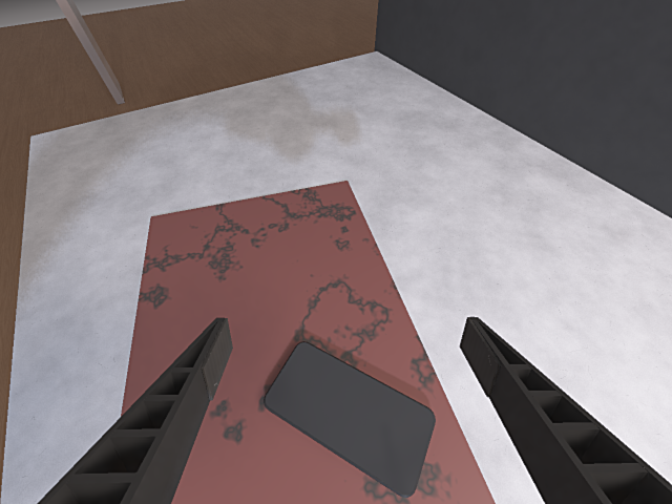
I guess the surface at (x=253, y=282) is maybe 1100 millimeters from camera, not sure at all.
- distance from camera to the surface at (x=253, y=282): 350 millimeters
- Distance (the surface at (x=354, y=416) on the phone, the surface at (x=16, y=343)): 357 millimeters
